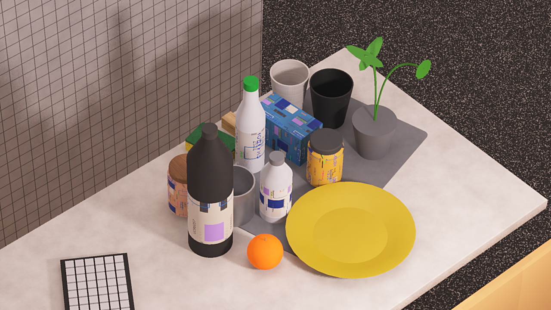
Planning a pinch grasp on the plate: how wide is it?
~25 cm
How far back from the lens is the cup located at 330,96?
~364 cm
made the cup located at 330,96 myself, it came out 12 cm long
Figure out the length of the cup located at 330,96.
12 cm
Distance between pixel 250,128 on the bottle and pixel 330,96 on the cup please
~29 cm
